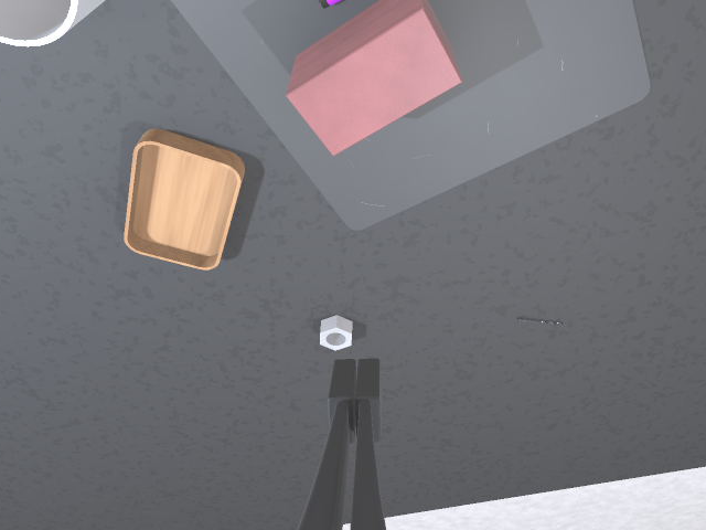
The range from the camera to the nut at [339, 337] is 0.554 metres.
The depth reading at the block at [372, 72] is 0.304 metres.
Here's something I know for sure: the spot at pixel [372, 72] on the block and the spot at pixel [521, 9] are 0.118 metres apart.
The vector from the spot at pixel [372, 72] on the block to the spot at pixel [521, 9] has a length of 0.118 metres.
